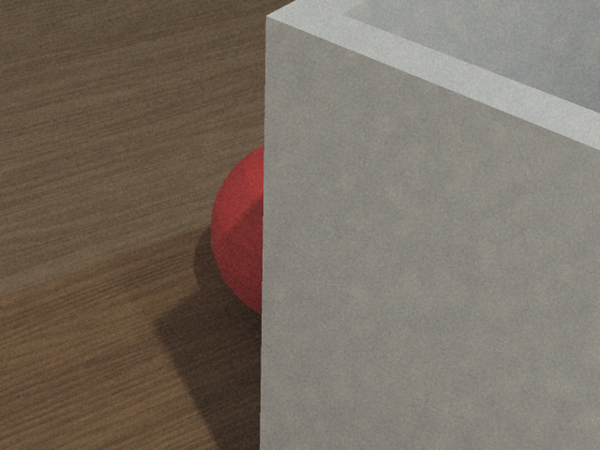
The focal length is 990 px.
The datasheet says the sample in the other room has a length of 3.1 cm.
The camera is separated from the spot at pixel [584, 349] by 18.8 cm.
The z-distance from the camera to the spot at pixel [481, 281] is 19.6 cm.
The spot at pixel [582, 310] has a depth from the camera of 18.4 cm.
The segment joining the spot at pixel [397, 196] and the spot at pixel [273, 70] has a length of 3.7 cm.
